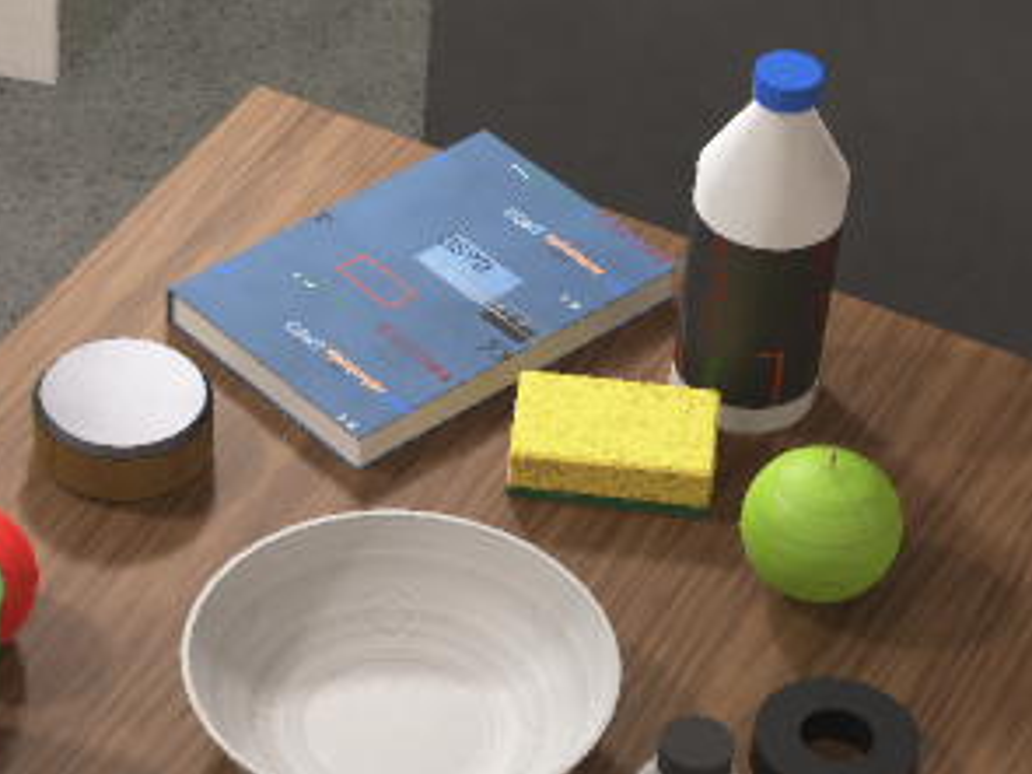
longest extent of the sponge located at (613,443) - 0.09 meters
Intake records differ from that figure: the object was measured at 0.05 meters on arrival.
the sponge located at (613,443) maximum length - 0.05 meters
